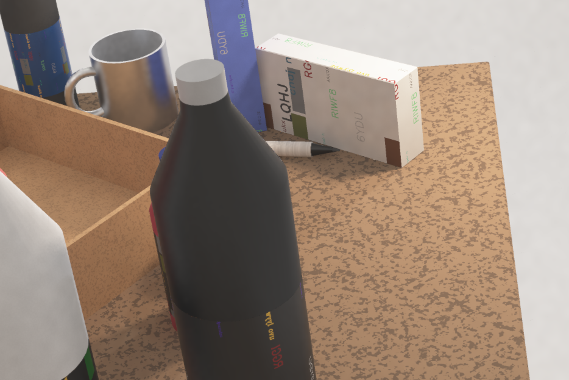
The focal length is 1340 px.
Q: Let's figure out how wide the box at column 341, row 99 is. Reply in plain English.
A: It measures about 10 cm.
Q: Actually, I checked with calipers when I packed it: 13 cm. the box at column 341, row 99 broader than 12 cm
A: yes
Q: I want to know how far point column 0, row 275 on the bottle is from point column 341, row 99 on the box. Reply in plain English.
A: It comes to 76 cm.
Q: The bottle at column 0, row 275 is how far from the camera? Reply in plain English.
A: The camera is 102 cm from the bottle at column 0, row 275.
